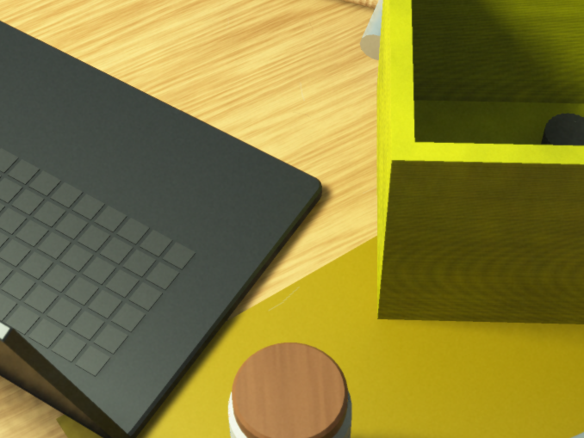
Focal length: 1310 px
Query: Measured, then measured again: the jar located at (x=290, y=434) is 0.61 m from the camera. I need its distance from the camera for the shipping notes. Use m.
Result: 0.61 m
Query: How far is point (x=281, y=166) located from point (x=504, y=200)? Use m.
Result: 0.191 m
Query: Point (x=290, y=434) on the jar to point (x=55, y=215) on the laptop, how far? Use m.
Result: 0.257 m
